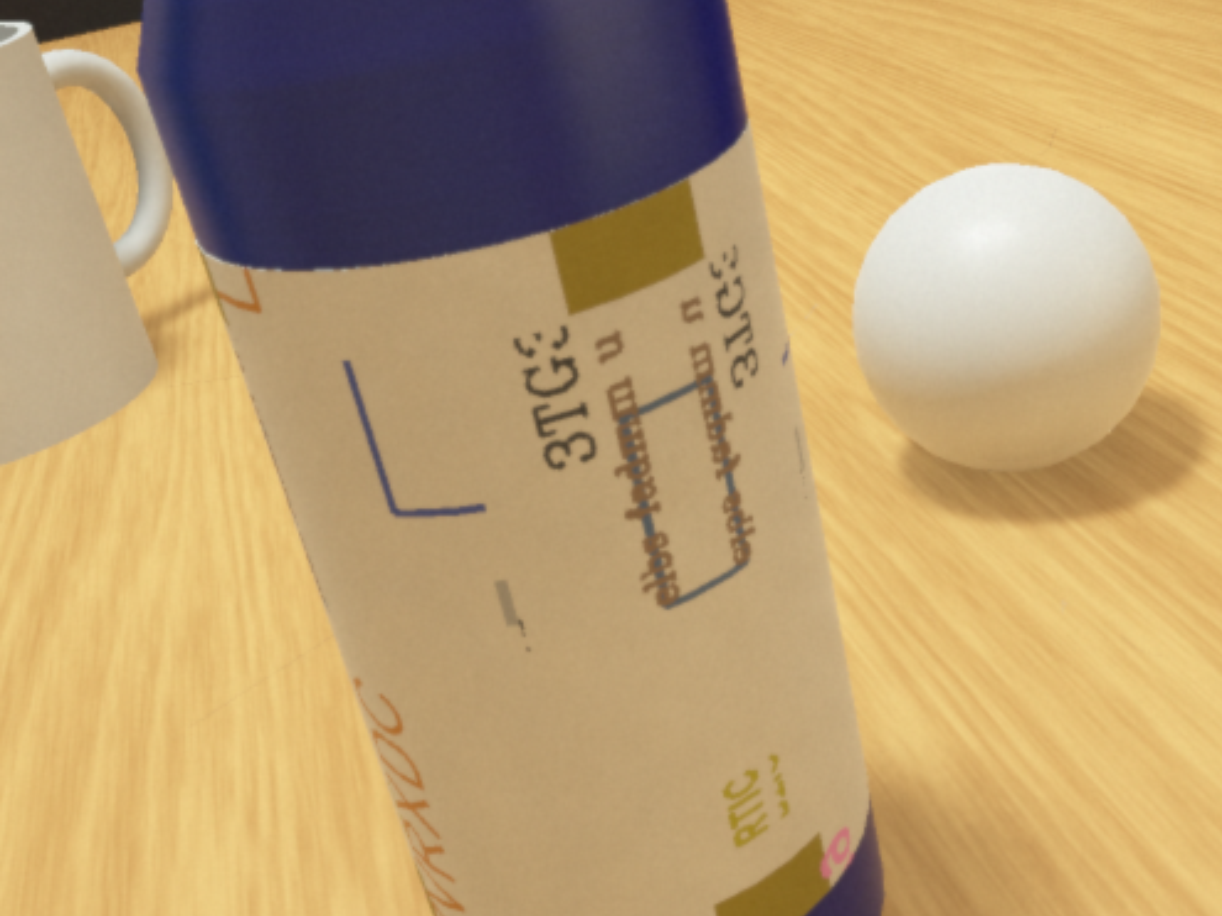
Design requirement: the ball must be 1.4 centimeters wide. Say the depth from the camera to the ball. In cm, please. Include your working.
True size ≈ 5.4 cm
Opposite edges: (868, 386), (1144, 248)
Size in the image = sqrt((1144 - 868)^2 + (386 - 248)^2) = 309 px
Focal length ≈ 1540 px
Distance from the camera = focal length * true size / size in the image = 1540 * 5.4 / 309 = 26.9 cm
